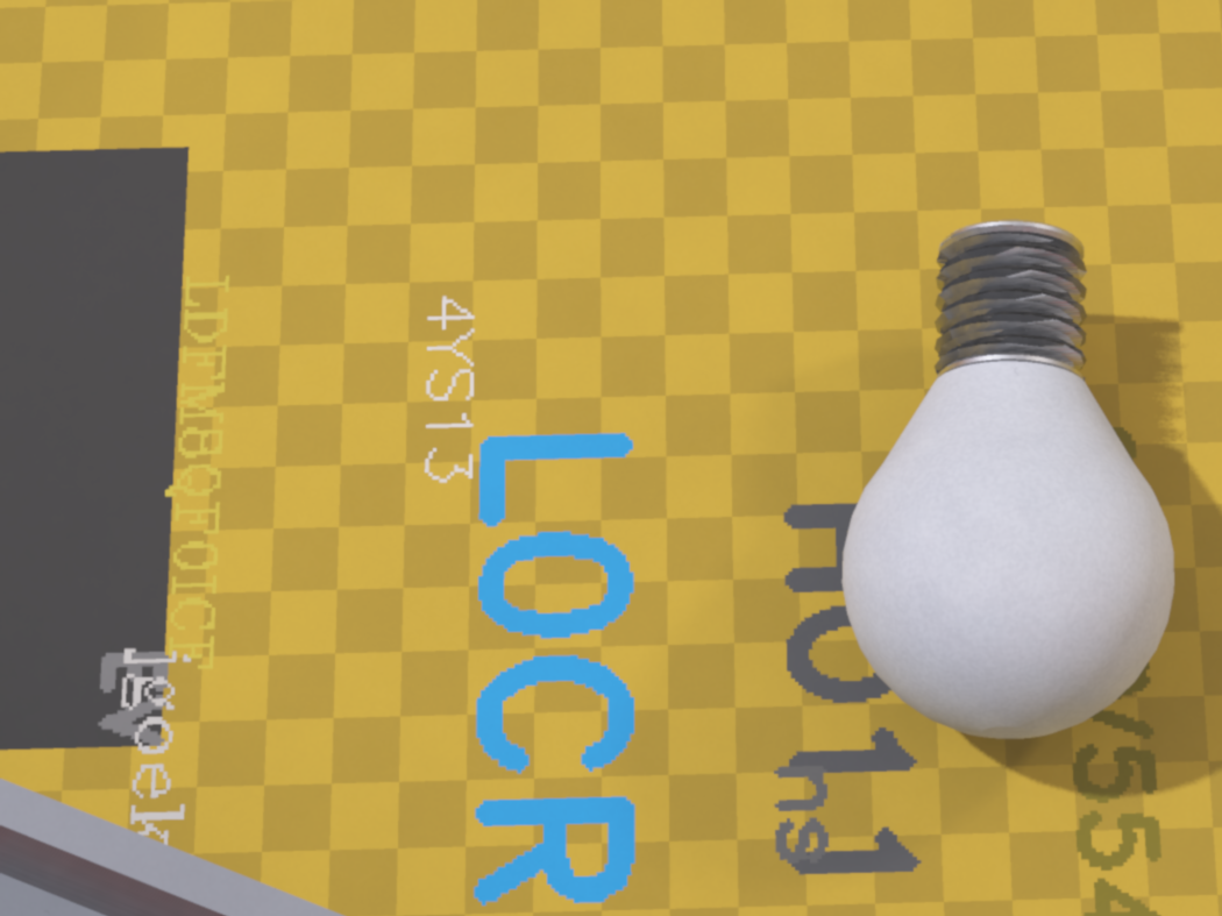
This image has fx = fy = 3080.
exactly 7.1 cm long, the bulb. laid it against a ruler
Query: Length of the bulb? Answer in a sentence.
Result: Along its longest axis, the bulb measures 7.1 cm.
